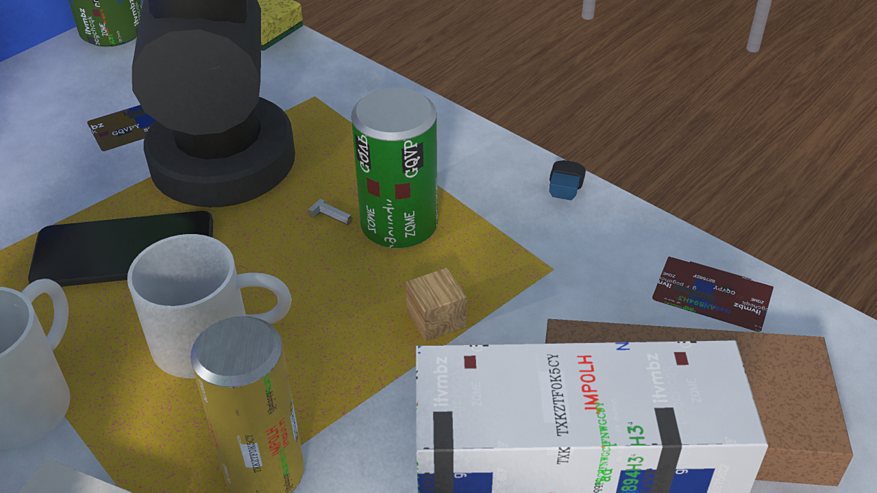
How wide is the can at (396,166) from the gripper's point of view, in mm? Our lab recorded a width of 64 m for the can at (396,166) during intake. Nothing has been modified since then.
I think there's been a mix-up: it looks like 64 mm, not 64 m.
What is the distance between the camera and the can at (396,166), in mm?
Estimated at 748 mm.
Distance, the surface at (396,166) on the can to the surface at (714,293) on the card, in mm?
That's roughly 272 mm.
